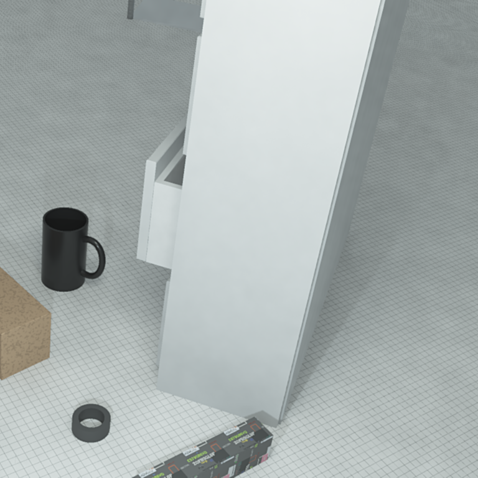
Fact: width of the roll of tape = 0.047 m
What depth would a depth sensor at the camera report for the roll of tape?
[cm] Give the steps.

Physical size ≈ 4.7 cm (given)
Edge pixels: (71, 423), (110, 423)
Size in the image = 110 − 71 = 39 px
Focal length ≈ 880 px
Depth = focal length × physical size / size in the image = 880 × 4.7 / 39 = 106.1 cm
